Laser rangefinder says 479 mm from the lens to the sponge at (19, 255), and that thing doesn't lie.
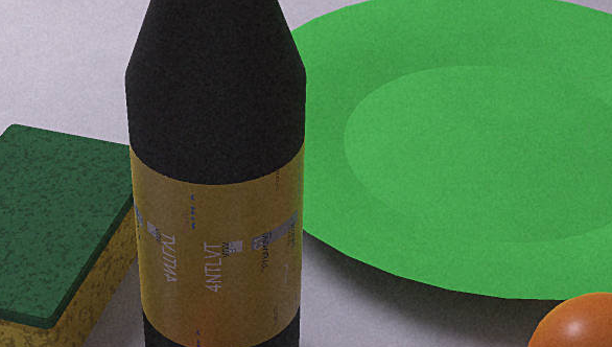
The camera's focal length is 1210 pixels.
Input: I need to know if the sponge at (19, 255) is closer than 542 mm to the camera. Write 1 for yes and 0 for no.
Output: 1
